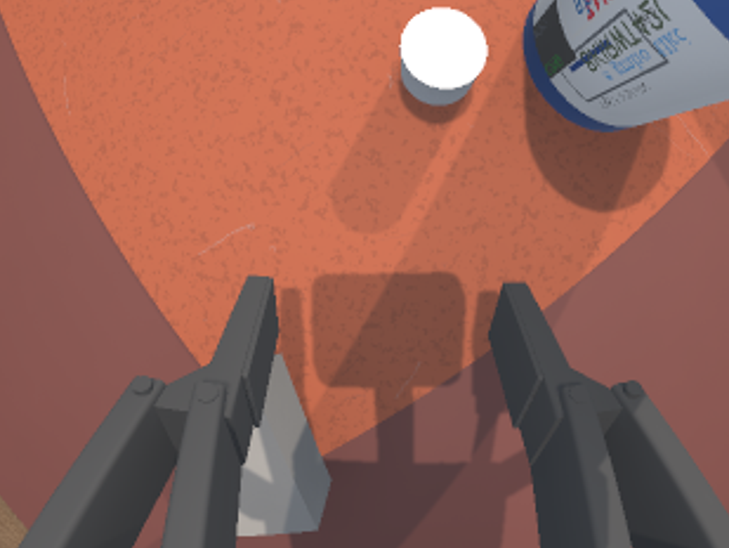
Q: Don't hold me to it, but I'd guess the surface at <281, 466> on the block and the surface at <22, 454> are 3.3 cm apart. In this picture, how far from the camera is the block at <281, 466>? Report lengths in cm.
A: ~14.1 centimeters.
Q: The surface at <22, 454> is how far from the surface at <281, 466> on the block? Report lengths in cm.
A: ~19.8 centimeters.
